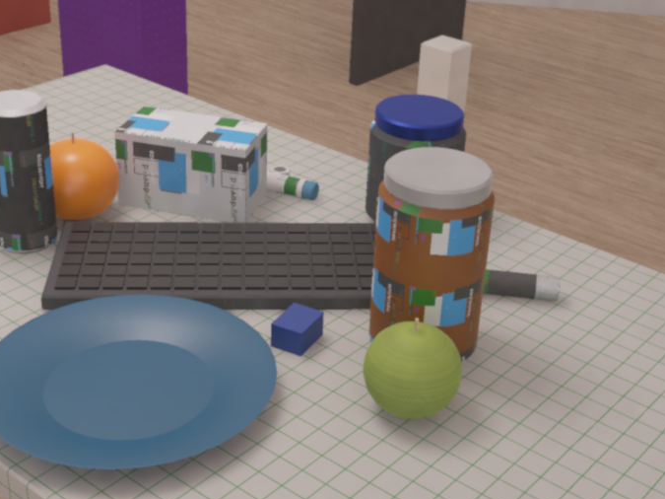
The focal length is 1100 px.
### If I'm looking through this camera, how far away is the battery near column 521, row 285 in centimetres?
92

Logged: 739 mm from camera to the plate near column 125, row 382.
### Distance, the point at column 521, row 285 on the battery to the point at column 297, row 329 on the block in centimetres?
19

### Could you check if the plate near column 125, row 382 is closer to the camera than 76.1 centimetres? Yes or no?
Yes.

